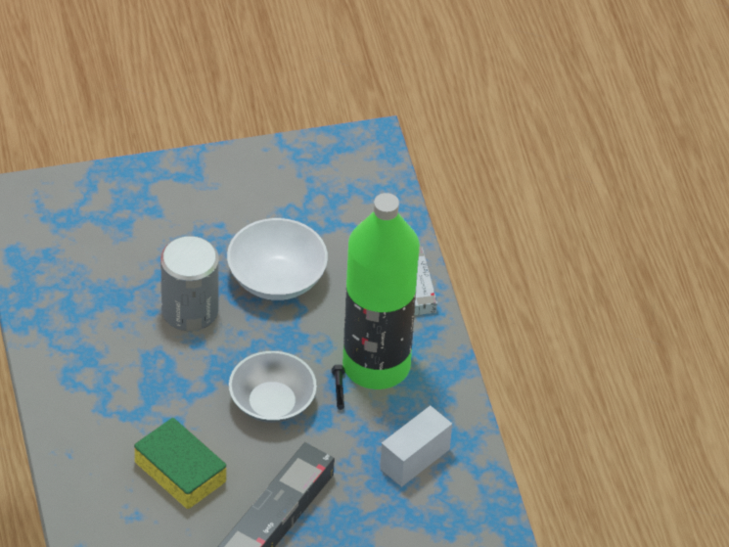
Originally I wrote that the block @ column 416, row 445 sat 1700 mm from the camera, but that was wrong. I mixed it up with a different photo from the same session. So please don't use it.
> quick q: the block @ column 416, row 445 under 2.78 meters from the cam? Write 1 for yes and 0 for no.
0
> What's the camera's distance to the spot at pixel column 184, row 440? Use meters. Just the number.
4.01
